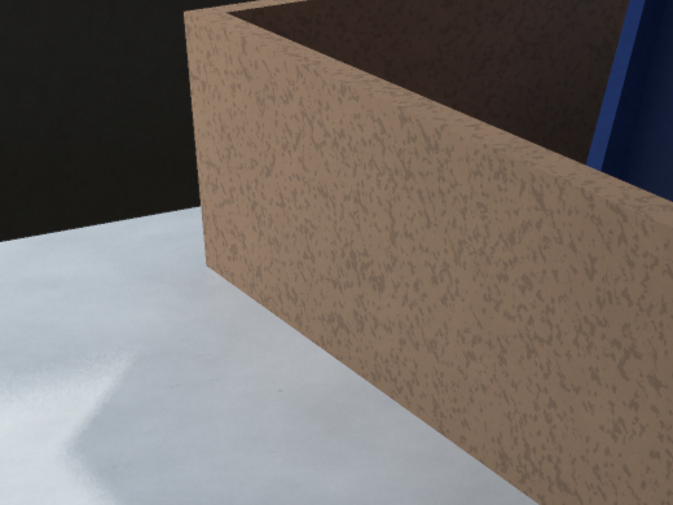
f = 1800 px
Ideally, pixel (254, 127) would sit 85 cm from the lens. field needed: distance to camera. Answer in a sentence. It's roughly 76.2 cm from the lens.
